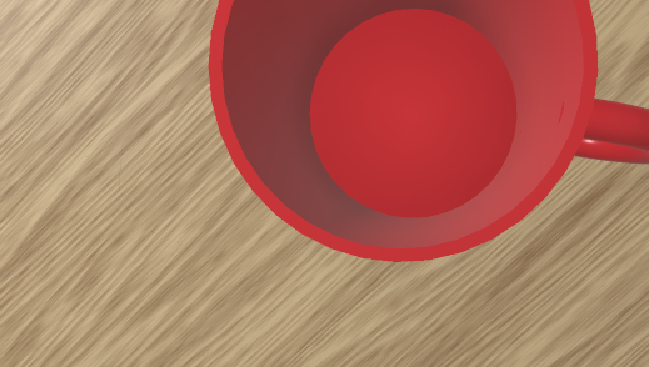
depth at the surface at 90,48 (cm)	24
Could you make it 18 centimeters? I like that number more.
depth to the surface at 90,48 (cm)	24
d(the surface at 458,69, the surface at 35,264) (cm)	19
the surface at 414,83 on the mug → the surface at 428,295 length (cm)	8
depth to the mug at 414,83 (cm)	22
